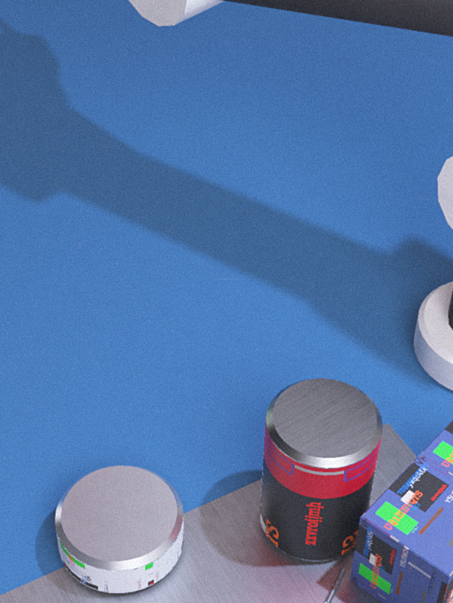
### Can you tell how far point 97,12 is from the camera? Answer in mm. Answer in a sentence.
Along the camera's viewing axis, point 97,12 is 1295 millimeters out.

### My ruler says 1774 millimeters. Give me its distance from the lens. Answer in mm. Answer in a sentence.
The scene depth at point 97,12 is 1774 millimeters.

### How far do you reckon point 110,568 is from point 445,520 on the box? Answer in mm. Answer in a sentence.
Point 445,520 on the box and point 110,568 are 294 millimeters apart.

